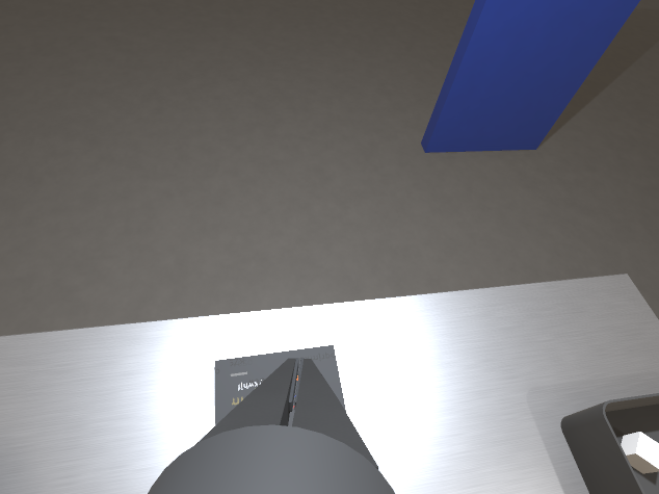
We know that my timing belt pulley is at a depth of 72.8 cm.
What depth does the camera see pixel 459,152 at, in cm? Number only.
181.8
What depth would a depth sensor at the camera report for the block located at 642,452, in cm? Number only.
40.8
